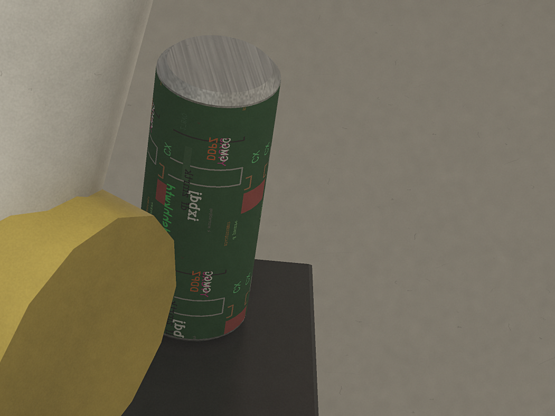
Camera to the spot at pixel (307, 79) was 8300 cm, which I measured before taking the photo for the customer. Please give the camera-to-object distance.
Roughly 262.2 cm. The 8300 cm figure must have the wrong number or unit.
